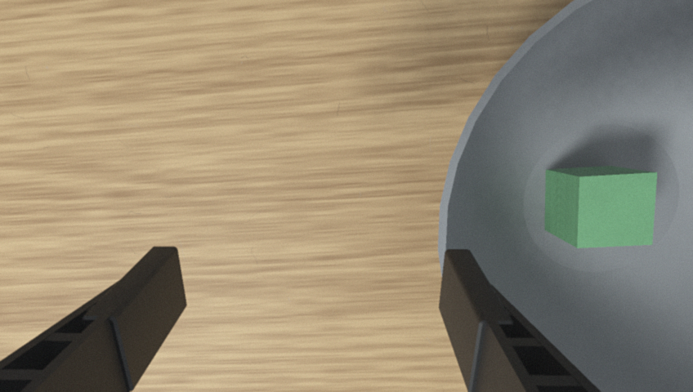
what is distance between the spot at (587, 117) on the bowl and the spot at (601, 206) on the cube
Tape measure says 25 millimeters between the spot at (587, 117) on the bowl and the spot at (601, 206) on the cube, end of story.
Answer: 25 millimeters
